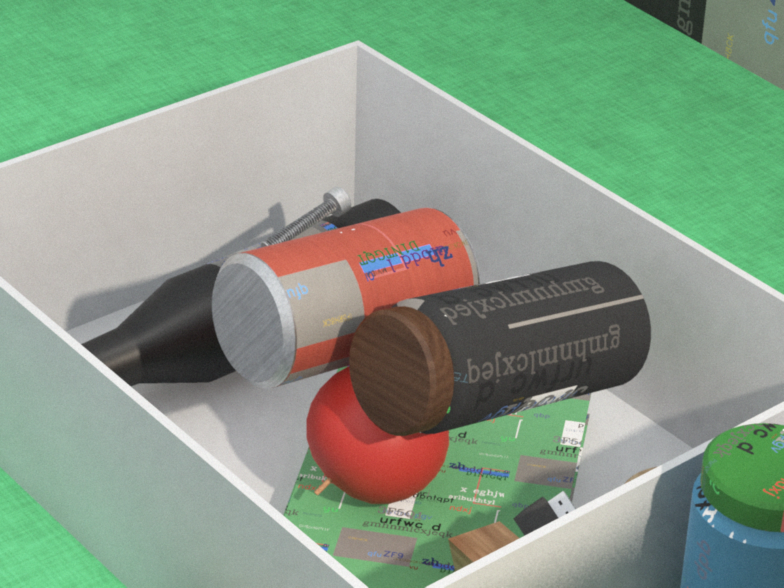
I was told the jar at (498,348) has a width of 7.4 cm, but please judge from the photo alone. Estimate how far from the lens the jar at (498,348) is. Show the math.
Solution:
Actual size ≈ 6.2 cm
Edge pixels: (483, 283), (516, 412)
Size in the image = √((516 - 483)² + (412 - 283)²) = 133 px
Focal length ≈ 2260 px
Distance = focal length × actual size / size in the image = 2260 × 6.2 / 133 = 105.4 cm
